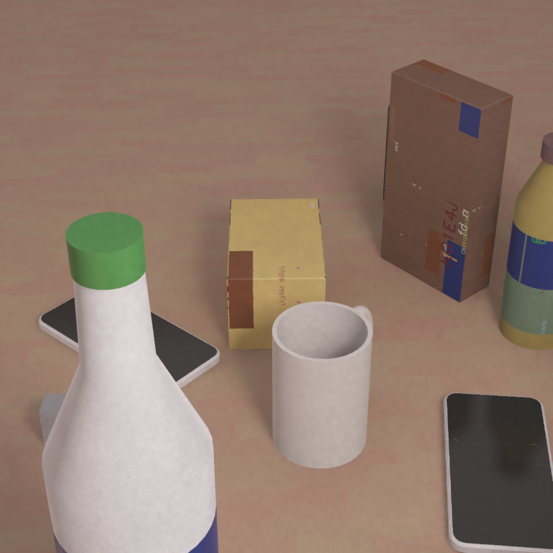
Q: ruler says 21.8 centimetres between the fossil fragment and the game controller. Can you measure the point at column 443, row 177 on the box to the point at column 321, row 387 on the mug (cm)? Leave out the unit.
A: 24
